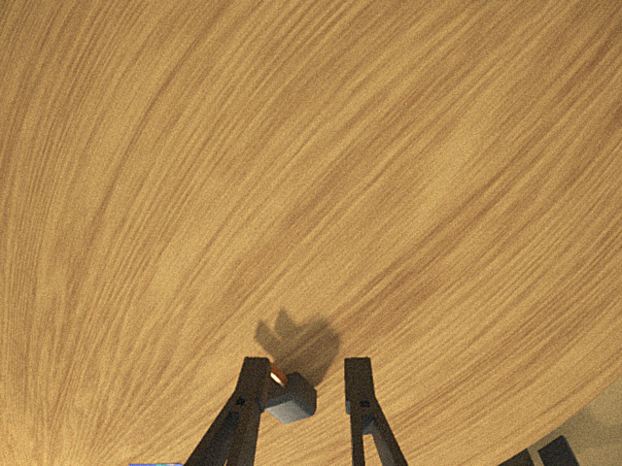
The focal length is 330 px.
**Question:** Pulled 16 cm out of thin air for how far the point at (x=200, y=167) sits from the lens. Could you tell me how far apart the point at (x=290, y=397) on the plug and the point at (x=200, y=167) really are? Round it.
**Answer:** 12 cm

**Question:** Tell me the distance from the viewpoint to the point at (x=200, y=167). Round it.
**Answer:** 13 cm

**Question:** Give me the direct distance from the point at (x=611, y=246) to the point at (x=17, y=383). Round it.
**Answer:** 50 cm

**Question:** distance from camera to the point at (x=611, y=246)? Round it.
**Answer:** 13 cm

